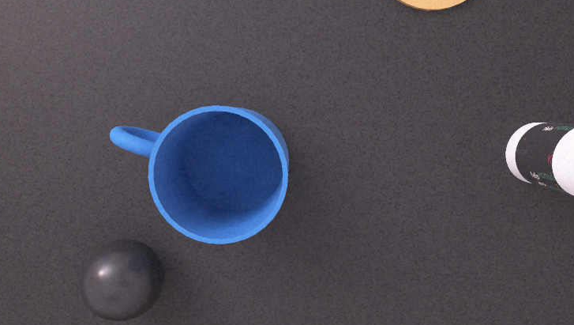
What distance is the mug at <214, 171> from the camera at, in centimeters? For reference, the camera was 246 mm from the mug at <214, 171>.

24.6 centimetres

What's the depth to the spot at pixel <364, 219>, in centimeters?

25.1 centimetres

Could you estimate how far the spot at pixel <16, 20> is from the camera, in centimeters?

24.2 centimetres

